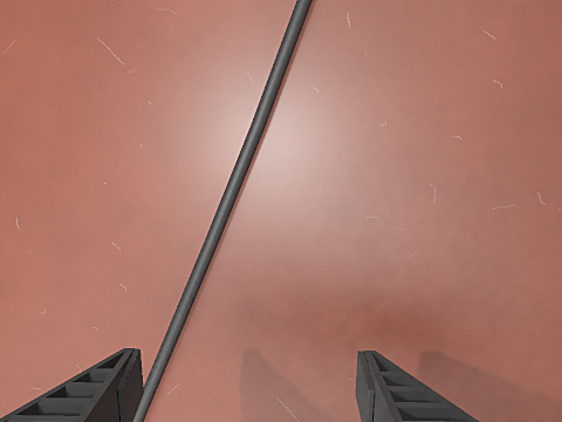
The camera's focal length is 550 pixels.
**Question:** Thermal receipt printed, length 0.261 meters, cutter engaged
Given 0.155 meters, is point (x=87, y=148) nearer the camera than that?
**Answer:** No.

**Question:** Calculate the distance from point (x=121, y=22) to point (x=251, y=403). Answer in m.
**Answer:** 0.172 meters.

